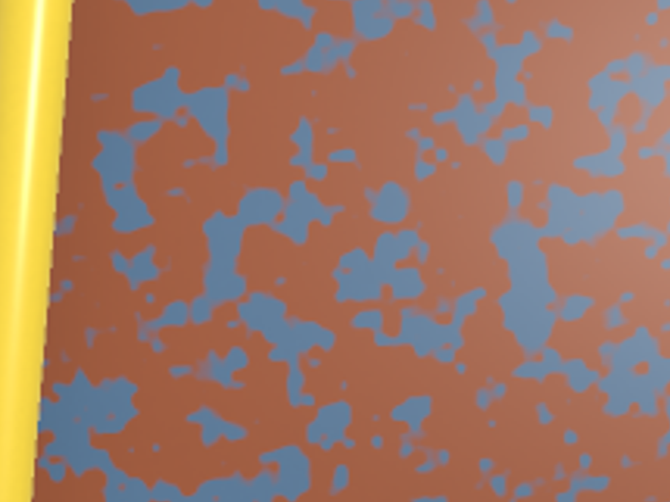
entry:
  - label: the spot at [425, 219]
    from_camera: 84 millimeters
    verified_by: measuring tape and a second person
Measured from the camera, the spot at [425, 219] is 84 millimeters away.
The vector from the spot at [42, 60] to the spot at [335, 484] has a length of 43 millimeters.
